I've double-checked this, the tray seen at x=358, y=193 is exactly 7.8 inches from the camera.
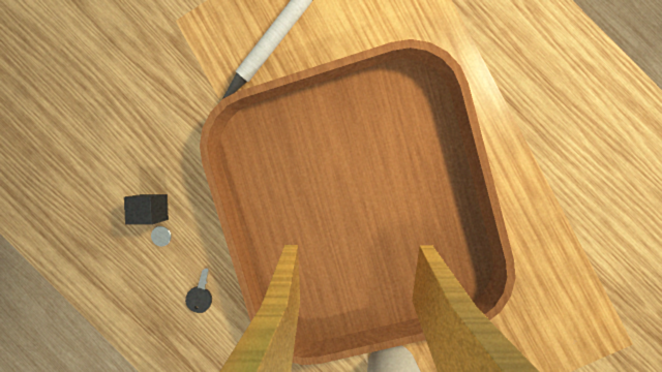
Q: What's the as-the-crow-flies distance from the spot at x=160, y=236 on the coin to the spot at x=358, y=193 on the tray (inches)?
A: 5.7
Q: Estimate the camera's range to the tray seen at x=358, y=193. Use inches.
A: 7.8
